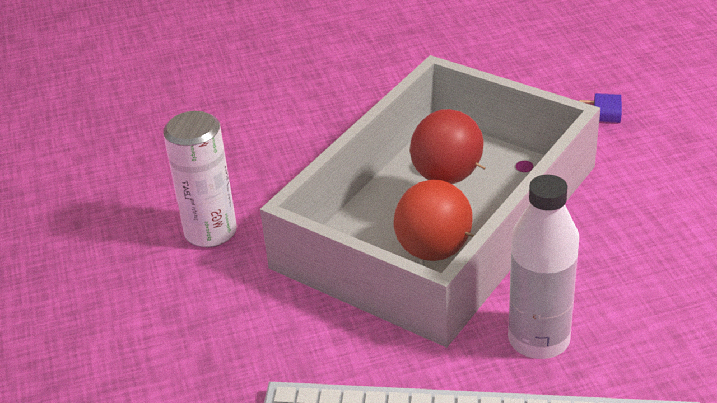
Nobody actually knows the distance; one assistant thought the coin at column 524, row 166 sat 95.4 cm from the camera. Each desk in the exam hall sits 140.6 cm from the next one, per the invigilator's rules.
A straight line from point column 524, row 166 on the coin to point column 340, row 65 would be 29.3 cm long.
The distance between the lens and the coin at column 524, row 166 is 119.4 cm.
